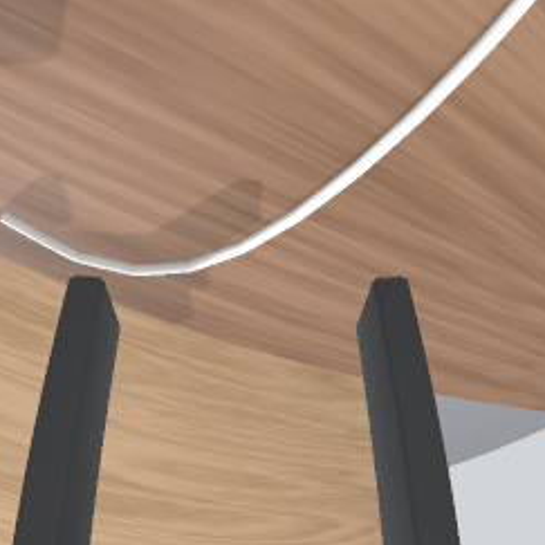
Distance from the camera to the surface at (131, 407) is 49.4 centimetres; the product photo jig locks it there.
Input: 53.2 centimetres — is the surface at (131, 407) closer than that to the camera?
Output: Yes
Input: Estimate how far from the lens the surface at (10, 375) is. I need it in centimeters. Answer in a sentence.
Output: The depth is 42.9 centimetres.
